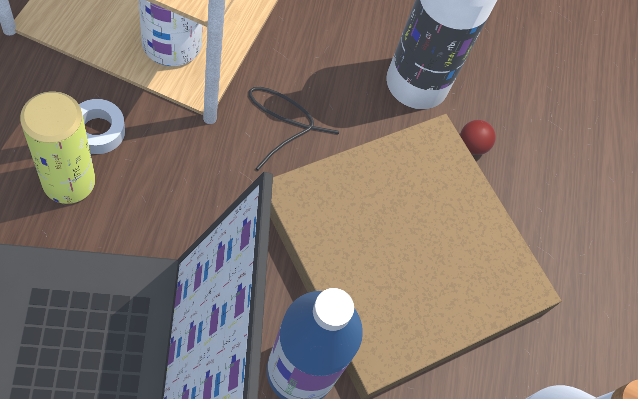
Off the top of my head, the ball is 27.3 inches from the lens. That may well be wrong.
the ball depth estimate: 35.5 inches
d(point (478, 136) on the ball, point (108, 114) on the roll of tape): 15.8 inches
